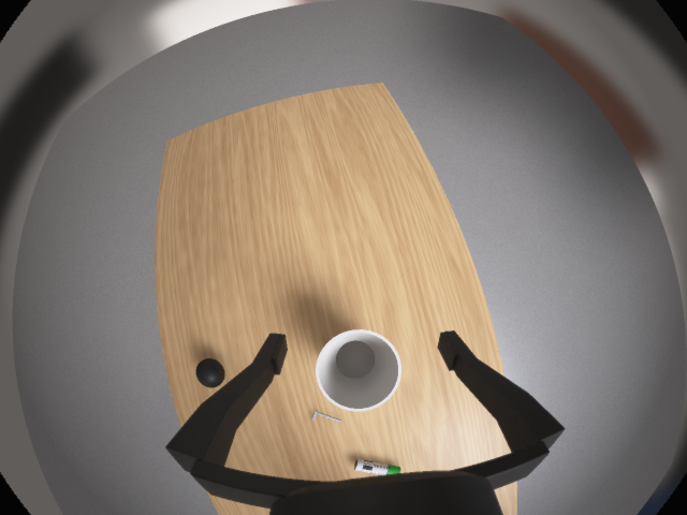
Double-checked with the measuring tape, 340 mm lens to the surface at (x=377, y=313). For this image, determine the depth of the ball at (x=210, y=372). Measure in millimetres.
approx. 279 mm

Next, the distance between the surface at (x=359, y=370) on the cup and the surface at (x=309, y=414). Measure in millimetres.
approx. 95 mm

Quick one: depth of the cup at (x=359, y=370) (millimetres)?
approx. 314 mm

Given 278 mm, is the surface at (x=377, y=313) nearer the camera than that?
no

